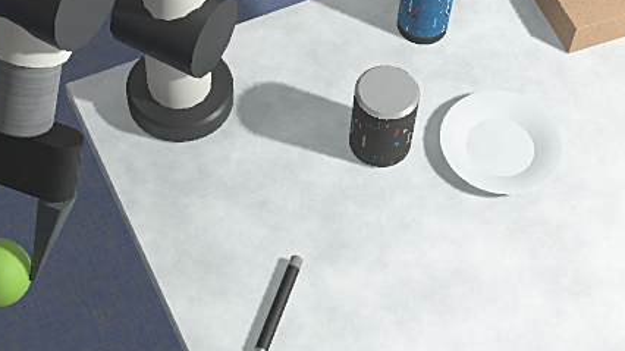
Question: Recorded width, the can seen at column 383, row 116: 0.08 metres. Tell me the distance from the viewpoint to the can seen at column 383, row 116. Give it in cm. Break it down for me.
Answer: Physical span ≈ 8.0 cm (from the question)
Edges: (353, 112), (414, 120)
Apparent span = √((414 − 353)² + (120 − 112)²) = 62 px
Focal length ≈ 1230 px
Distance = focal length × physical span / apparent span = 1230 × 8.0 / 62 = 158.7 cm
